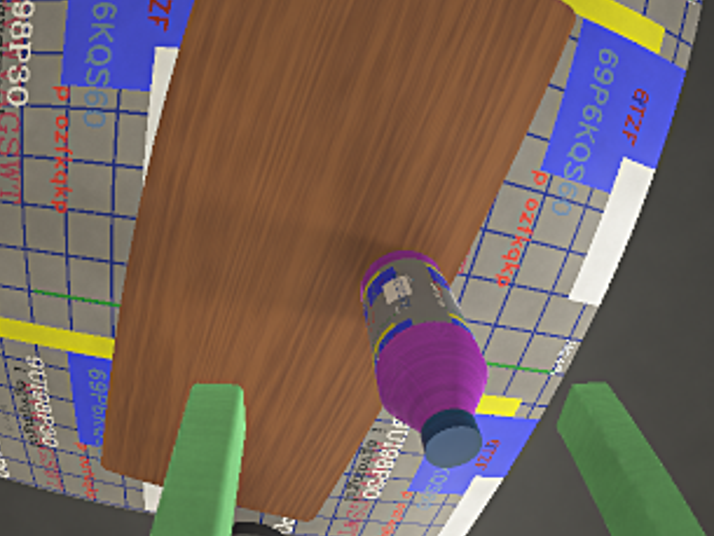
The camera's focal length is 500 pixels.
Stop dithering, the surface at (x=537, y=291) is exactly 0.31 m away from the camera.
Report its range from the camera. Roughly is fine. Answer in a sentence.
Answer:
It's 0.31 m, as stated.
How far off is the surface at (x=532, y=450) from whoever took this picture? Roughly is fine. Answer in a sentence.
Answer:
The camera is 1.35 m from the surface at (x=532, y=450).
